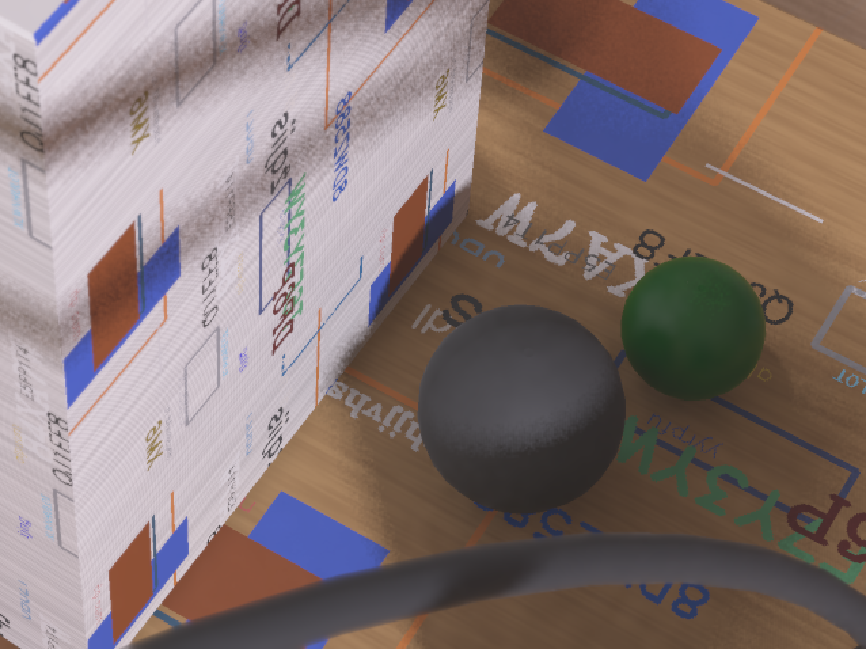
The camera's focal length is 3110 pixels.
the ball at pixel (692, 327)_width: 3 centimetres.
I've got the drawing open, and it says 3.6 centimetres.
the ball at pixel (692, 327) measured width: 3.6 centimetres.
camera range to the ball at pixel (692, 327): 77.9 centimetres.
